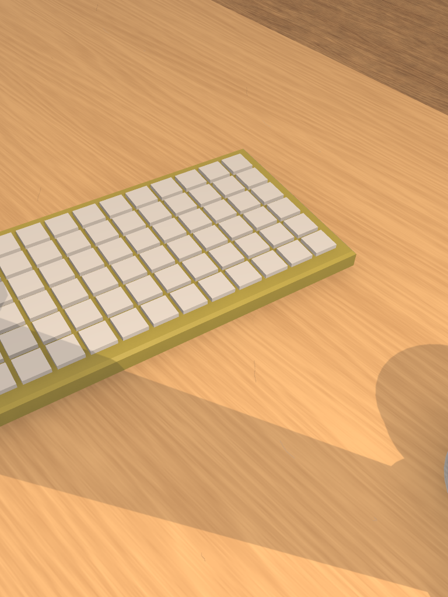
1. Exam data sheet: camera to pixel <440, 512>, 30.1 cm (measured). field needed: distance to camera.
30.1 cm
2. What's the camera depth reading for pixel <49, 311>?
approximately 35.2 cm
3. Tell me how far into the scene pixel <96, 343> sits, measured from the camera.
approximately 33.9 cm
